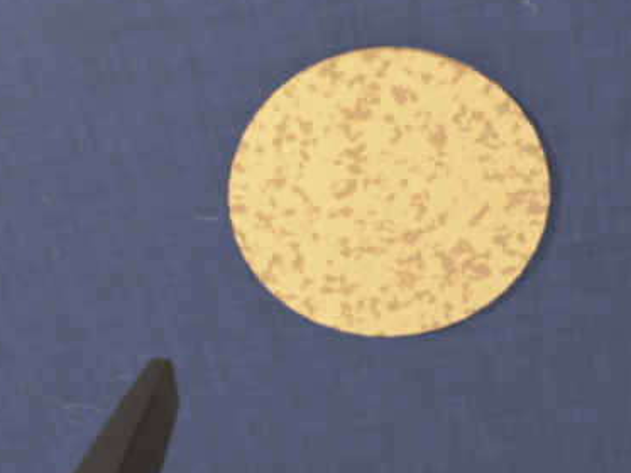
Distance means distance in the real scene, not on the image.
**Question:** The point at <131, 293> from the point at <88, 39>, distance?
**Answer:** Around 86 mm.

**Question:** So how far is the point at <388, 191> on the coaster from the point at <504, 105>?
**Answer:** Around 43 mm.

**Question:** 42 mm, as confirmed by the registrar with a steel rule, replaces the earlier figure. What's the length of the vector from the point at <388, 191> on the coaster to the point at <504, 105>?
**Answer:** 42 mm.

